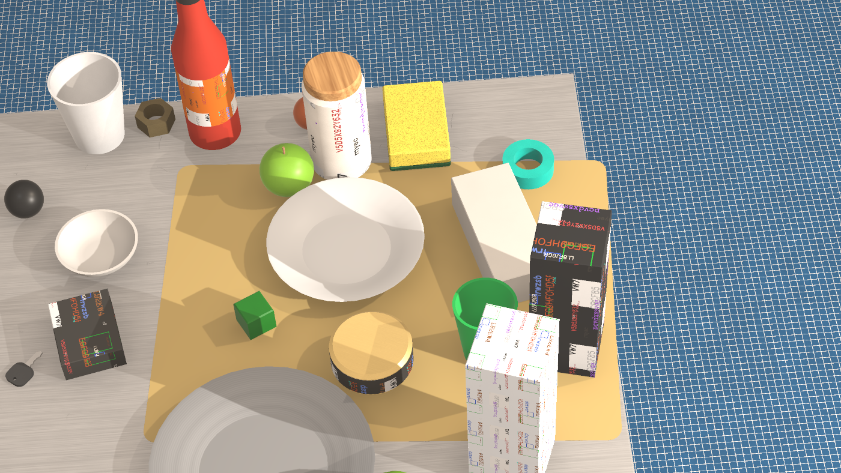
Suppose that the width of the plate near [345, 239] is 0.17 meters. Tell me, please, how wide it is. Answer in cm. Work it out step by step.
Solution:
Real size = 17.0 cm (your figure)
No estimate is needed, so the answer is 17.0 cm.
